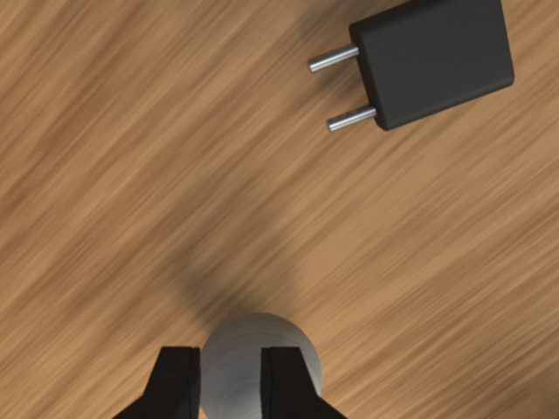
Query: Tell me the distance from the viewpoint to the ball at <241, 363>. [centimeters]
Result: 15.5 centimeters
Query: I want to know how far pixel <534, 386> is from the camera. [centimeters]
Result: 21.1 centimeters
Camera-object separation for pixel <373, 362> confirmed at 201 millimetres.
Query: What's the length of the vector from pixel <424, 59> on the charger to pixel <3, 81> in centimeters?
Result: 12.6 centimeters
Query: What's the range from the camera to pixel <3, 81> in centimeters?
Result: 15.3 centimeters
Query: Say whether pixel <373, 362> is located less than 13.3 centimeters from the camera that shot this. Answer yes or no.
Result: no
